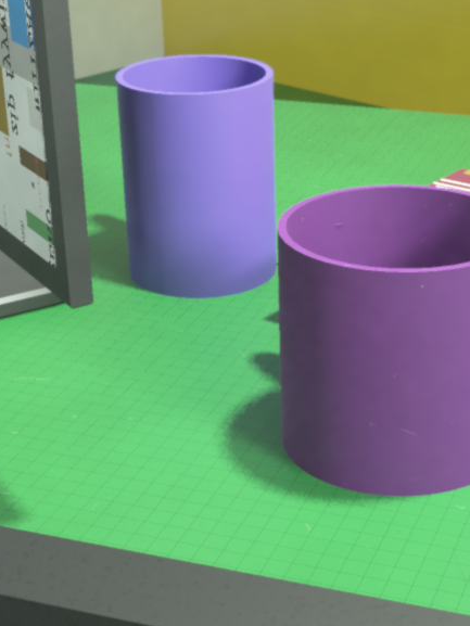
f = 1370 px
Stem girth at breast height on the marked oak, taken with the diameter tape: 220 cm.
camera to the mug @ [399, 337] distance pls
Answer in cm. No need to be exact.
45 cm
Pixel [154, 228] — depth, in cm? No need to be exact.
64 cm
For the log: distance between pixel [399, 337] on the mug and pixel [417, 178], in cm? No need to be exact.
36 cm
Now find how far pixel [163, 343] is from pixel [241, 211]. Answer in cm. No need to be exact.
8 cm
